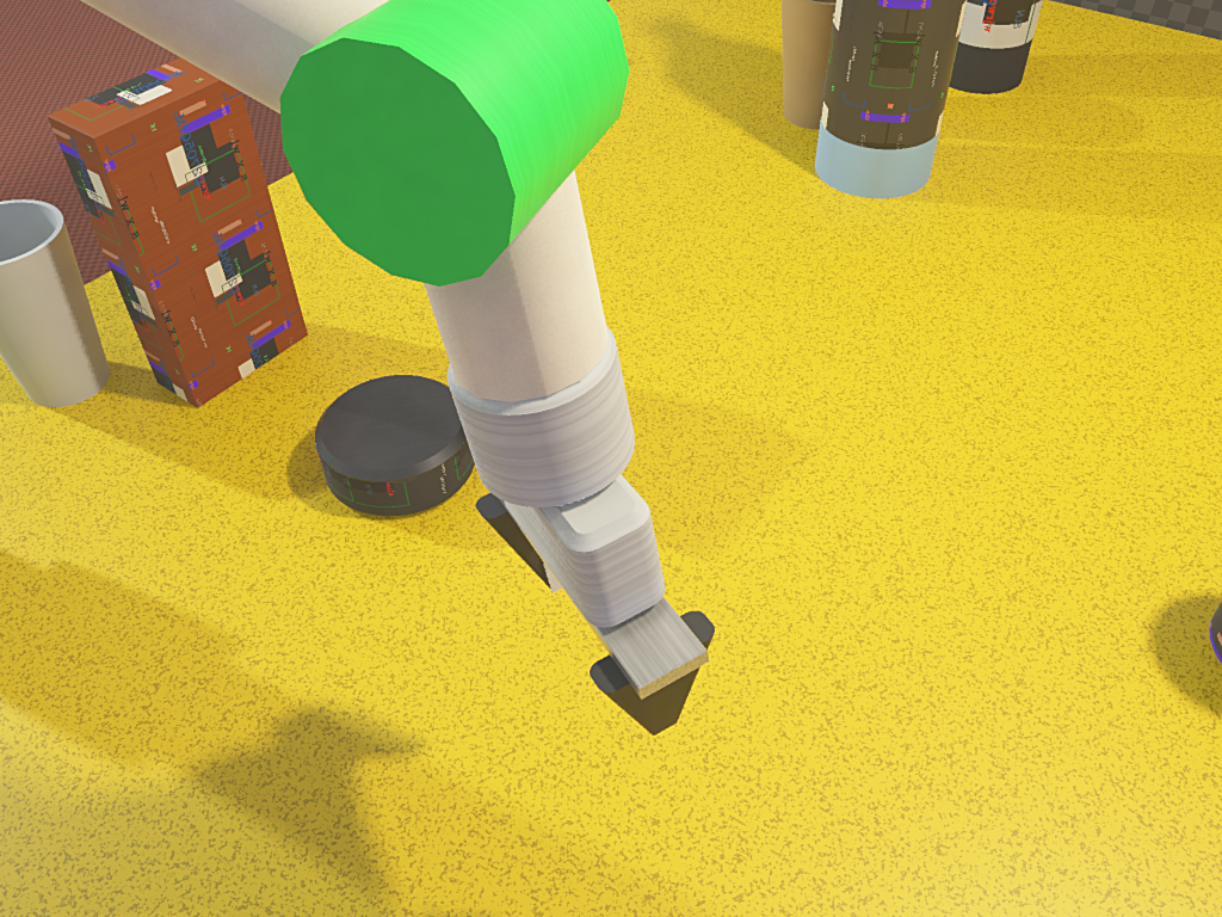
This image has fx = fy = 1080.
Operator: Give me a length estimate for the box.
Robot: Roughly 180 millimeters
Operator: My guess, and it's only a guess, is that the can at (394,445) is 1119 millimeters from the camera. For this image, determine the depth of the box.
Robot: Roughly 589 millimeters
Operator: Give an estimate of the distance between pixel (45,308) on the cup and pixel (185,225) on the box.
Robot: Roughly 96 millimeters
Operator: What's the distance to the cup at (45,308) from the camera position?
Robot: Roughly 604 millimeters
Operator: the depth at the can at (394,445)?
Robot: Roughly 573 millimeters
